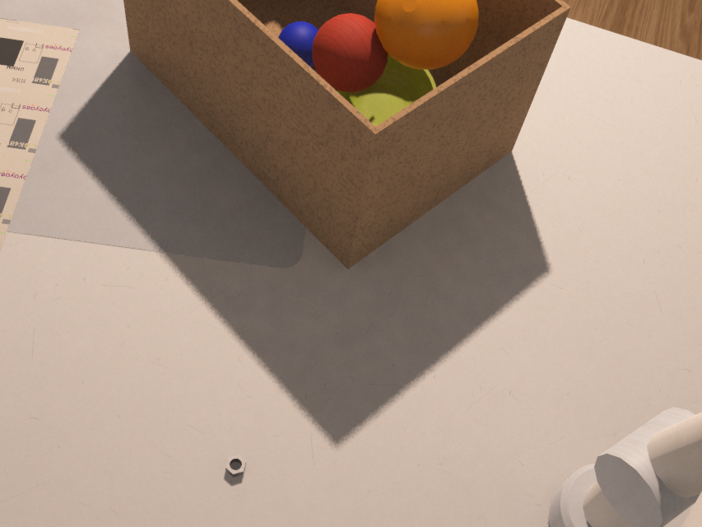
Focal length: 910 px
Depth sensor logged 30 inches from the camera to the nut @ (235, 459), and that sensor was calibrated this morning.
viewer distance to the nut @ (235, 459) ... 30 inches
